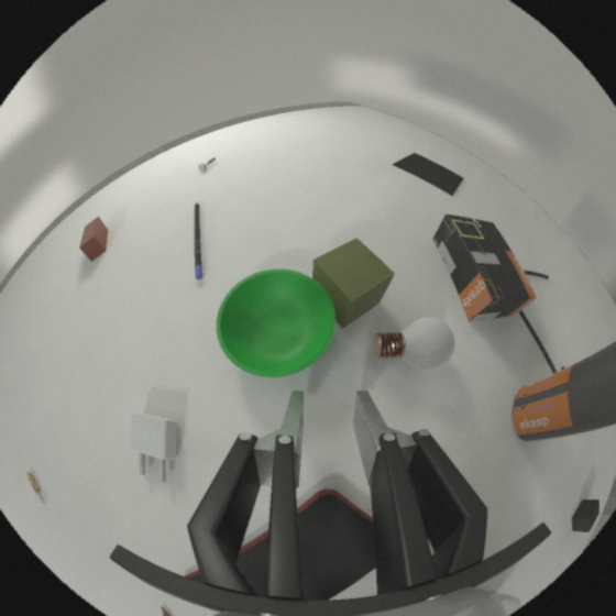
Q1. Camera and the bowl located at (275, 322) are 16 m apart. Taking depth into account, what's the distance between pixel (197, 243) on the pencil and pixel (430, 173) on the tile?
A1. 36.2cm.

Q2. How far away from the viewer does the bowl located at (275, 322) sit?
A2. I think there's been a mix-up: it looks like 16.3cm, not 16 m.

